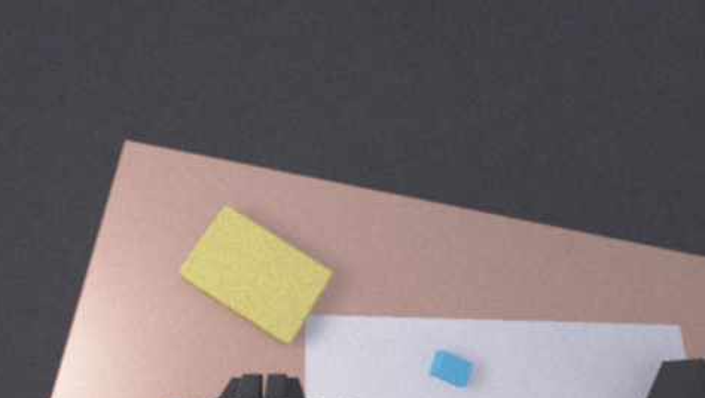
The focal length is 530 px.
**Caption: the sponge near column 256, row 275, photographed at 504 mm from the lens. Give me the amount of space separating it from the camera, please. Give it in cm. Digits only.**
50.4

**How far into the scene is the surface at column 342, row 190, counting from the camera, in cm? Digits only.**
59.1

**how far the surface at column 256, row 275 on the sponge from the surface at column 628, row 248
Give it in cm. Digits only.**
43.3

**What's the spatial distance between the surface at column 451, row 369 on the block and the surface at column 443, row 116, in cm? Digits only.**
145.8

